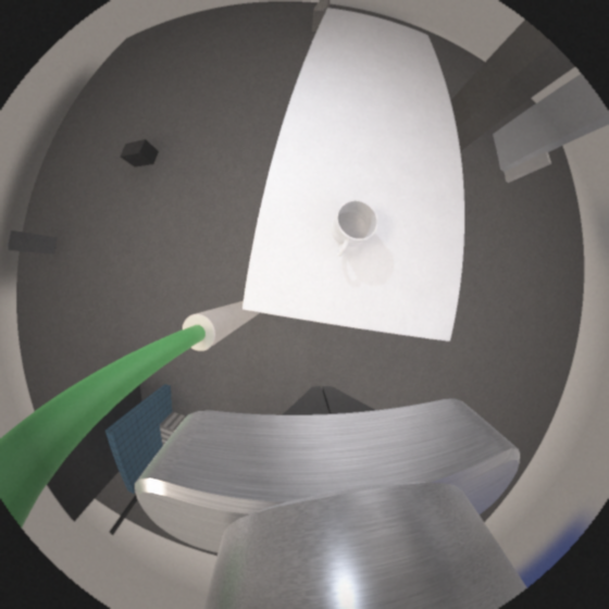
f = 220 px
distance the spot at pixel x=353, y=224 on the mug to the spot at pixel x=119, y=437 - 152 centimetres.
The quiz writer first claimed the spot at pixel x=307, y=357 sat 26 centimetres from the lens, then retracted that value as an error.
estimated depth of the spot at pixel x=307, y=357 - 148 centimetres.
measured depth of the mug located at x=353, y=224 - 49 centimetres.
